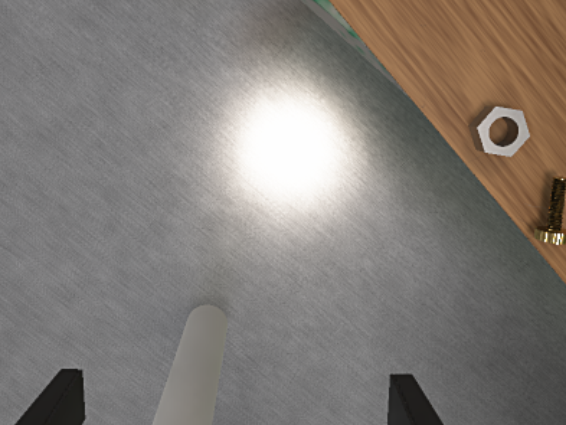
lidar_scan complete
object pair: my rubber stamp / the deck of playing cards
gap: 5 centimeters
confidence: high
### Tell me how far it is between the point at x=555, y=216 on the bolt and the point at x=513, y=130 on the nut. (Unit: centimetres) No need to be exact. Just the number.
4

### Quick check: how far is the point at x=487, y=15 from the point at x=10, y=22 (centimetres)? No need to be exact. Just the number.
108

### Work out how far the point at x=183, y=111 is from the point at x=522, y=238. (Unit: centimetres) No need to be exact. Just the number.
77

